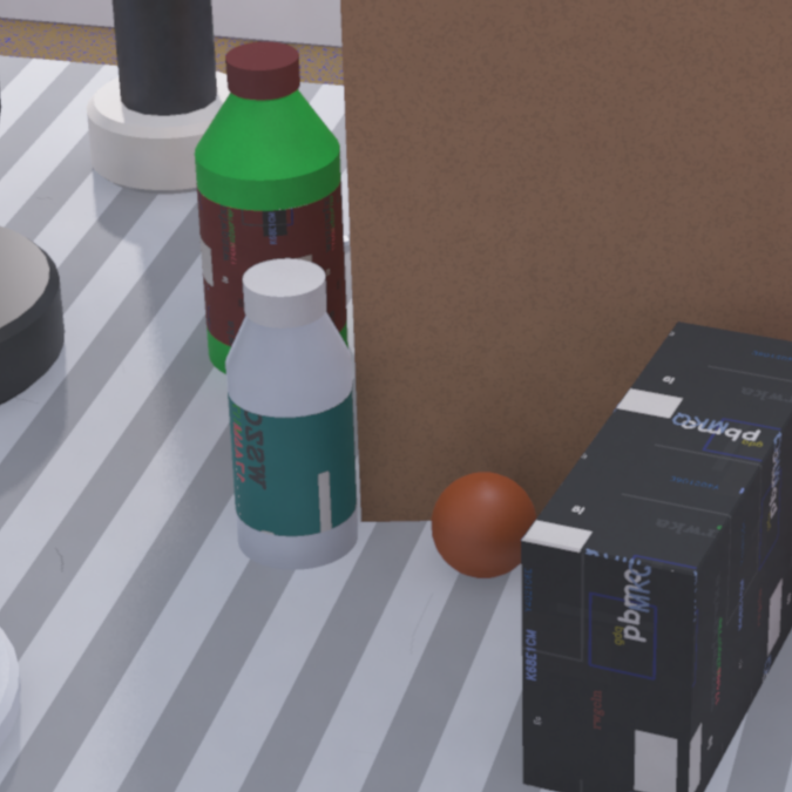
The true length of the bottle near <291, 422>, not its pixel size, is 11.9cm.
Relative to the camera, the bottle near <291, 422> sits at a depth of 103.3cm.
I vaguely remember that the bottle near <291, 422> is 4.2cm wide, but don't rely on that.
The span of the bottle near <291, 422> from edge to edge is 4.6cm.
